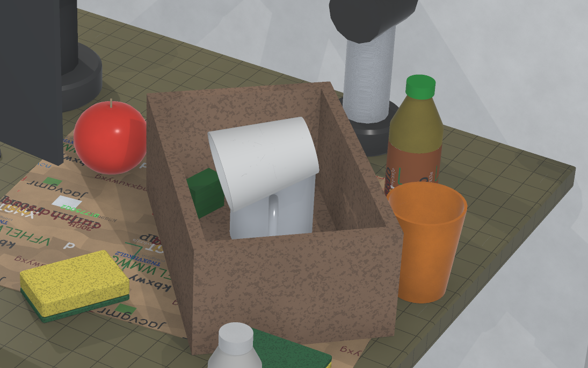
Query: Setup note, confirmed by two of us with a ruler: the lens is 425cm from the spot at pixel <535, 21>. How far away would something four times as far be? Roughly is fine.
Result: That would be 1700cm.
